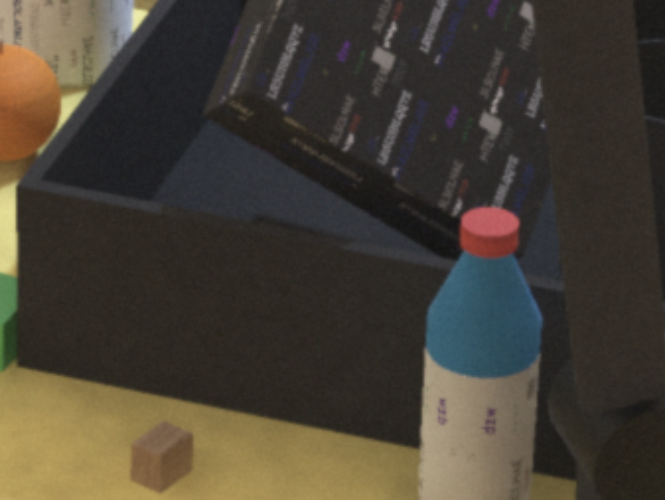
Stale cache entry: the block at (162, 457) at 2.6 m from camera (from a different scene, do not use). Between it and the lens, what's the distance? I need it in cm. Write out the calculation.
Real span ≈ 3.5 cm
Opposite edges: (131, 457), (192, 457)
Span in the image = 192 - 131 = 61 px
Focal length ≈ 4740 px
Depth = focal length × real span / span in the image = 4740 × 3.5 / 61 = 272.0 cm
